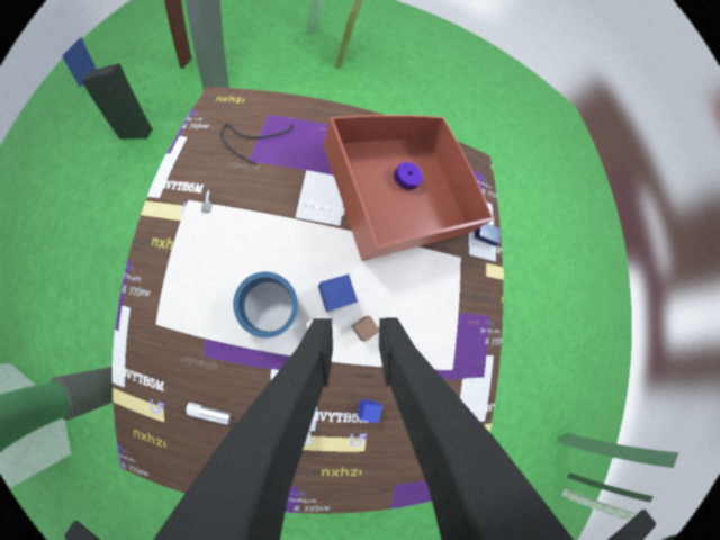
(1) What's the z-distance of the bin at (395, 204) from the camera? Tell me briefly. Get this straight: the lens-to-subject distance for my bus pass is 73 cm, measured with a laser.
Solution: Roughly 47 cm from the viewpoint.
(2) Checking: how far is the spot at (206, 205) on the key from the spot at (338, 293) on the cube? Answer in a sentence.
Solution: It comes to 27 cm.
